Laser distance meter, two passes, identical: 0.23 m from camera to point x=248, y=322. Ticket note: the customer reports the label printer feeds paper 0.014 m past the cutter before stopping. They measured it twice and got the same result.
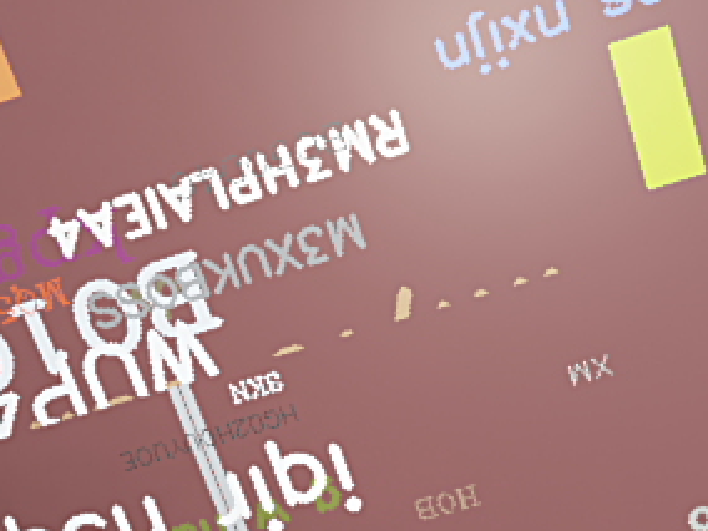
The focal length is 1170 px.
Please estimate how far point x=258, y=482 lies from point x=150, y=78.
around 0.084 m
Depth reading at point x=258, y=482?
around 0.24 m
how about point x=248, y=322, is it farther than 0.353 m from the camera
no
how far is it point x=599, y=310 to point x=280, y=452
around 0.07 m
